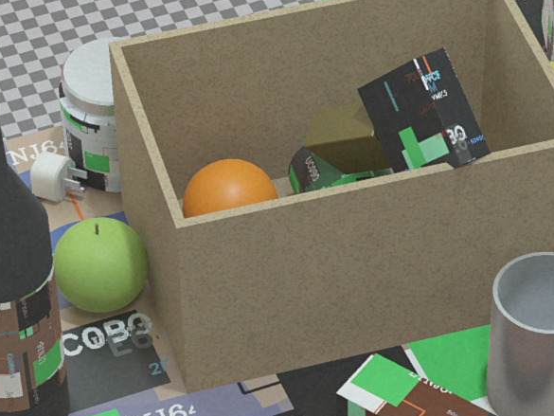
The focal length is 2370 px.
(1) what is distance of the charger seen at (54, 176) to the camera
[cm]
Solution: 184
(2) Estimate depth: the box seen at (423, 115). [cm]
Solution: 164
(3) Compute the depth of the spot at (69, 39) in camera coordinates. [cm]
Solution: 343
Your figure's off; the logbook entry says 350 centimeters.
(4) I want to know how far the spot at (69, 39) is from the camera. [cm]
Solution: 350
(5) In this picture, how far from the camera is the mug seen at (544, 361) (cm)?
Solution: 167
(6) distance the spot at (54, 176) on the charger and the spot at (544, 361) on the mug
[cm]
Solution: 44
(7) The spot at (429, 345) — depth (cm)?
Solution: 178
